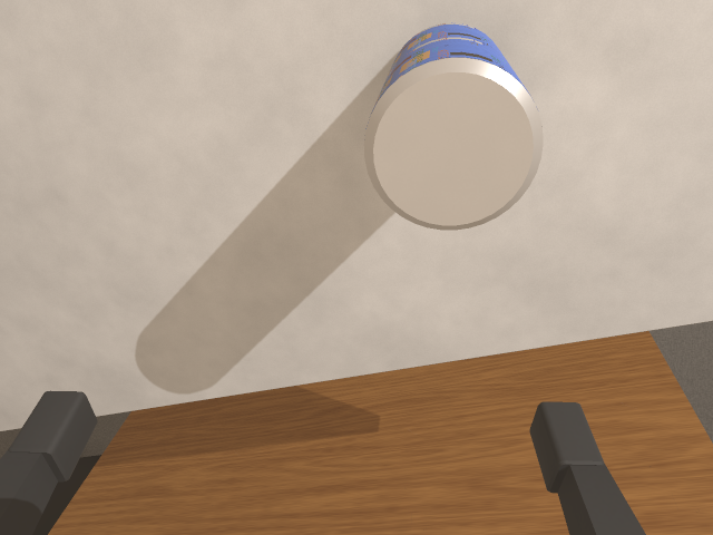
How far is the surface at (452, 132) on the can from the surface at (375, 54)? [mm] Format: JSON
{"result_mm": 129}

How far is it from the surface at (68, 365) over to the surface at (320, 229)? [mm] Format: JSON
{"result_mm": 275}

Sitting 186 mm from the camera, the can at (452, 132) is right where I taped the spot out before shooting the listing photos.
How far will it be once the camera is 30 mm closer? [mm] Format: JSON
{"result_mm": 156}

